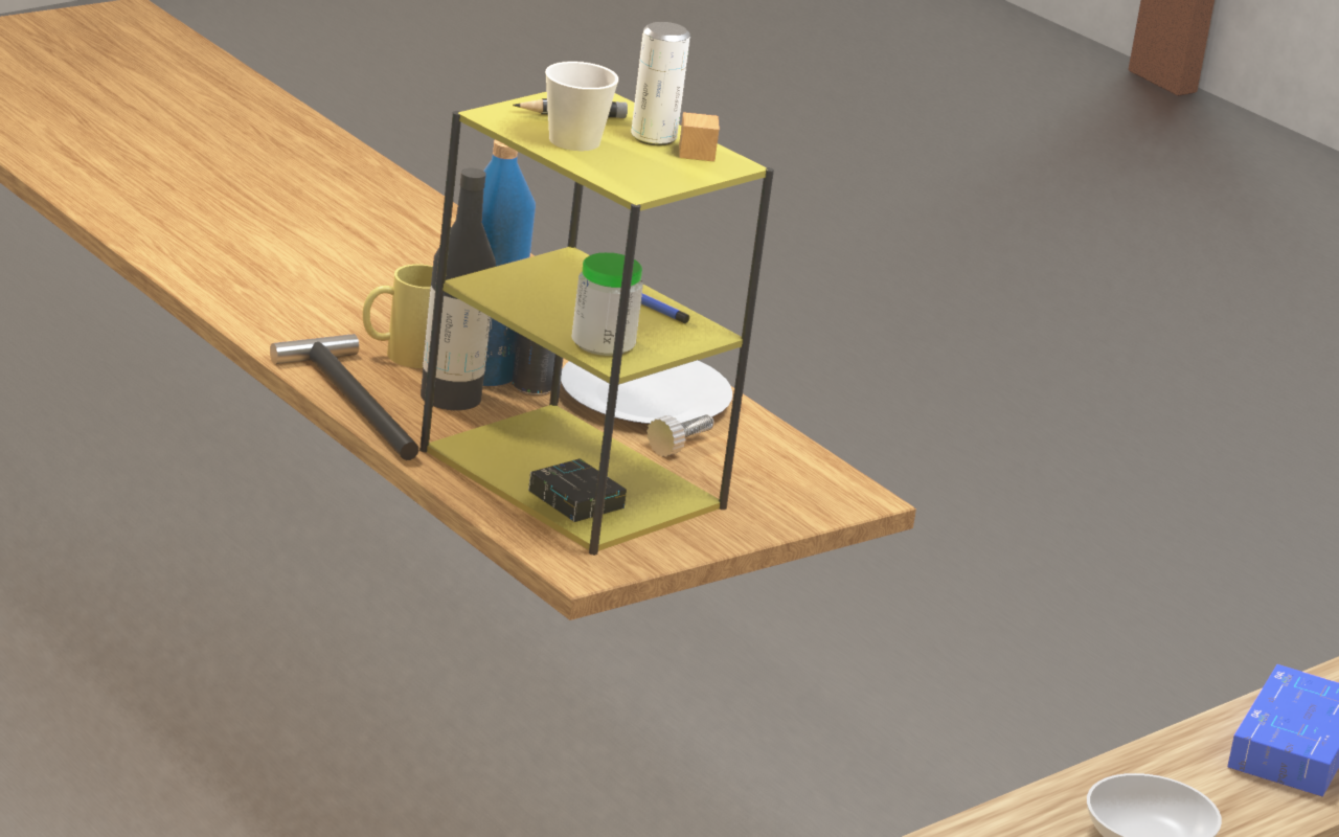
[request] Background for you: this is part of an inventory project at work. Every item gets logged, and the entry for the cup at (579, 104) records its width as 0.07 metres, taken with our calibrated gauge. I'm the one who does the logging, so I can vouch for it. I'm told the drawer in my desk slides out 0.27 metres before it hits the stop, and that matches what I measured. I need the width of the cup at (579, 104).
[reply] 0.07 metres wide.
